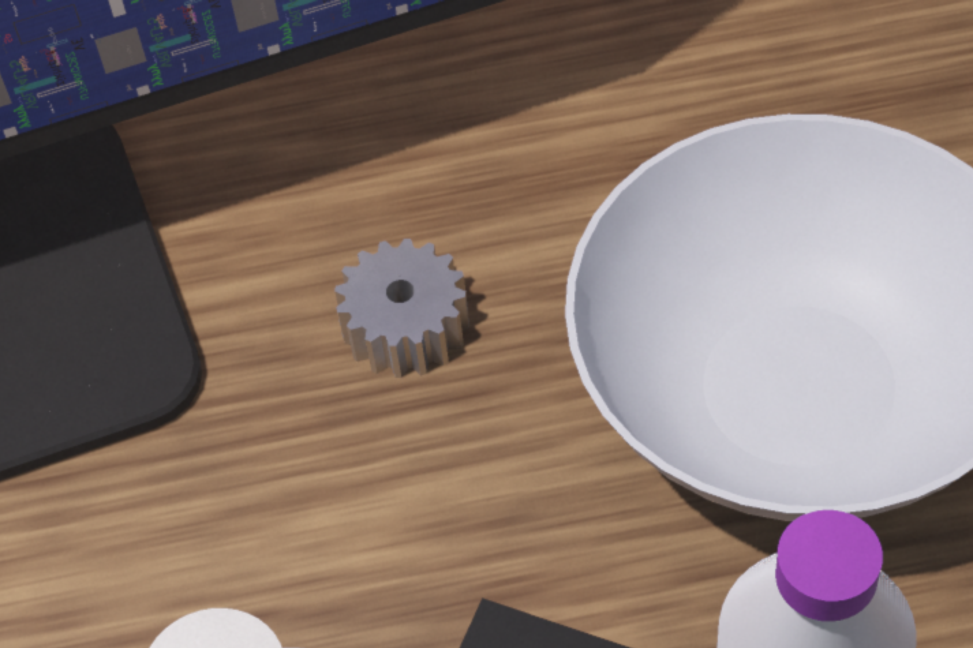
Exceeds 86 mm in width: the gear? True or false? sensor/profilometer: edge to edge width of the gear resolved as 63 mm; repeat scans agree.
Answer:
false
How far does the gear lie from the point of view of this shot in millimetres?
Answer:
roughly 1020 mm
